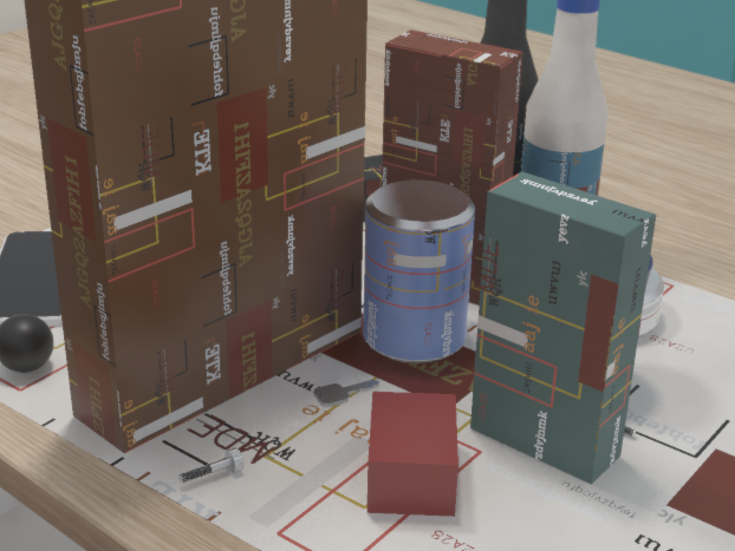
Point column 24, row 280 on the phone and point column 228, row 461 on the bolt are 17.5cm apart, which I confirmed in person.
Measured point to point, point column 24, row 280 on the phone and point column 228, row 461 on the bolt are 17.5cm apart.
